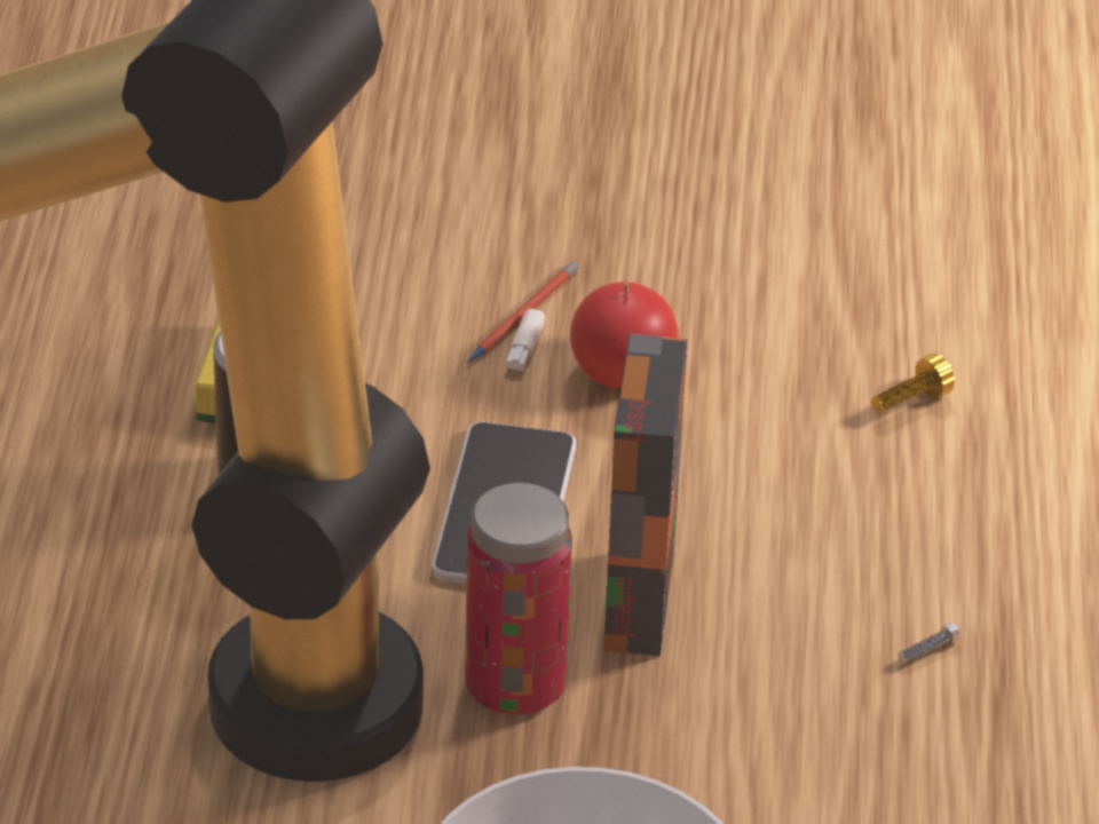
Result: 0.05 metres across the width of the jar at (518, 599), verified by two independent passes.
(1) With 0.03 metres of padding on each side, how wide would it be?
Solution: 0.11 metres
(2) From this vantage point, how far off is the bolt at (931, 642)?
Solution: 1.96 metres
